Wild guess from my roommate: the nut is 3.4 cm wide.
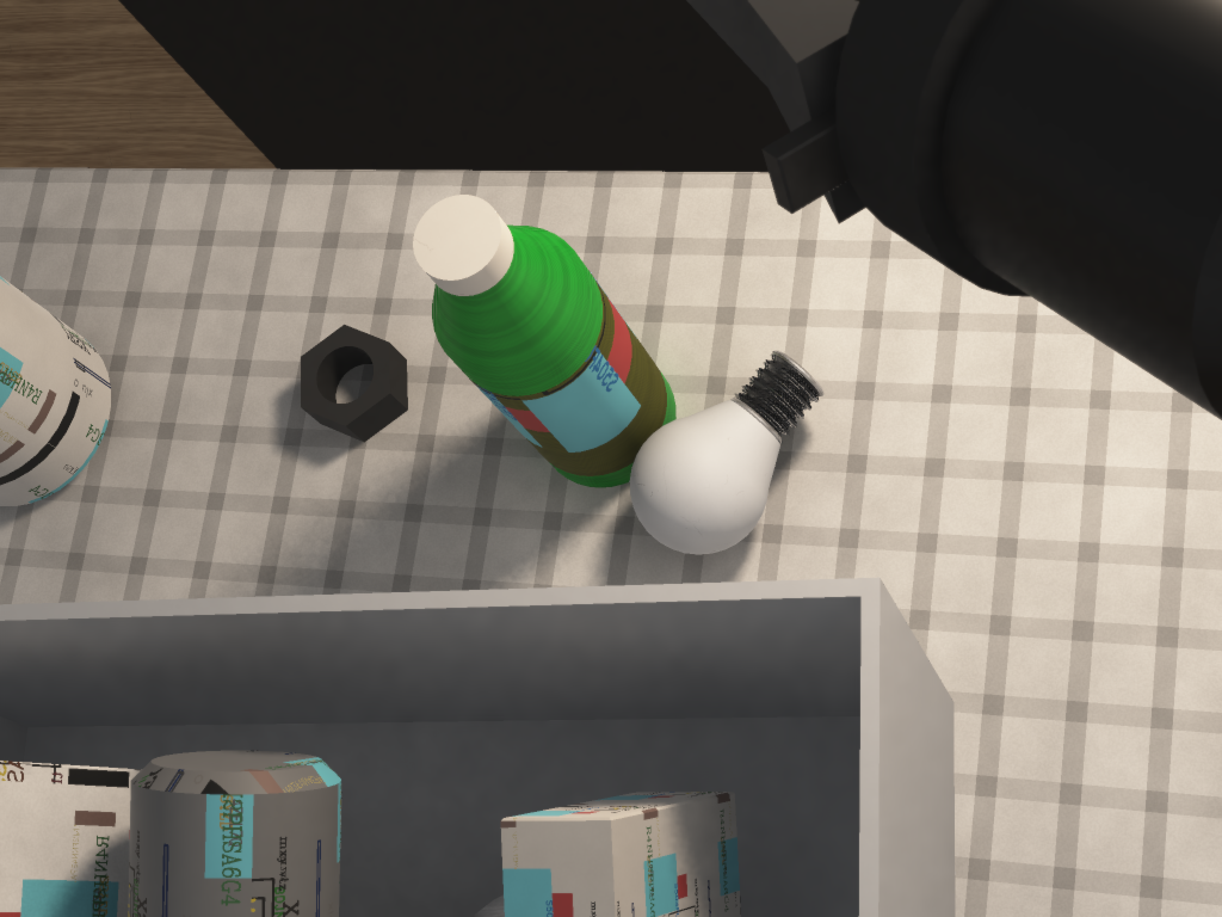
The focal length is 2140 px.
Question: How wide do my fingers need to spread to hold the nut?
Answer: approximately 4.3 cm

